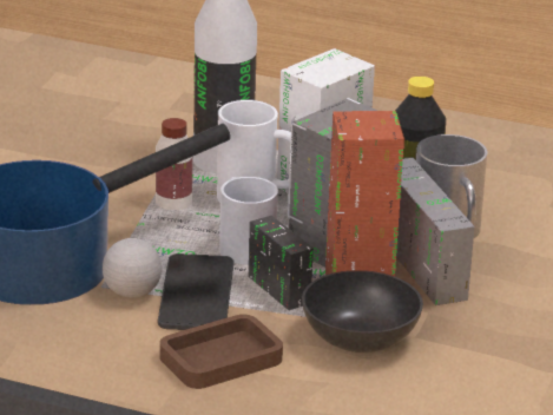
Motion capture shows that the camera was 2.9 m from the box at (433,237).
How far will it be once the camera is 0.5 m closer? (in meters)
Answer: 2.4
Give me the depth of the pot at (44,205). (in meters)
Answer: 3.1
